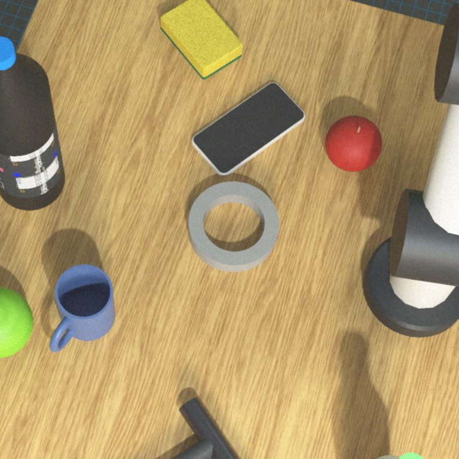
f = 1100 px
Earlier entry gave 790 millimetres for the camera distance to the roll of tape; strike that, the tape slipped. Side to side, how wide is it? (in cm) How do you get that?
Distance from the camera: about 134.8 cm
Endpoints: (187, 226), (278, 226)
Span in pixels = 278 - 187 = 91 px
Real span = distance from the camera * span in pixels / focal length = 134.8 * 91 / 1100 = 11.2 cm
